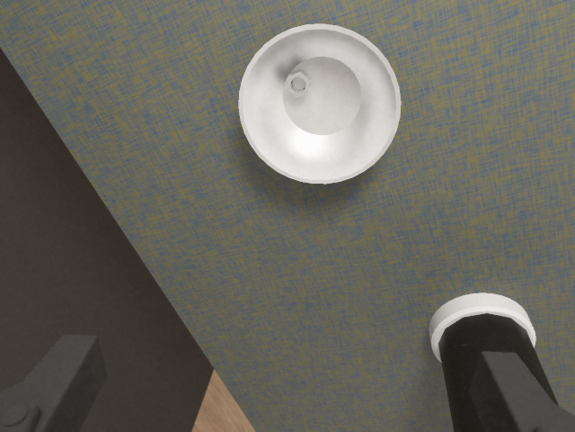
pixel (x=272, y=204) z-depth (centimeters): 37.5
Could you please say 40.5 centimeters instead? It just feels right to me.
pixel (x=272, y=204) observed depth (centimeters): 37.5
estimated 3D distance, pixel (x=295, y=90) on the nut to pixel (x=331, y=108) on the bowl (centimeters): 3.1
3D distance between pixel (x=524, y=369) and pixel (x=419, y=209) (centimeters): 26.4
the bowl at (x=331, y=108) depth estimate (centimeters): 31.9
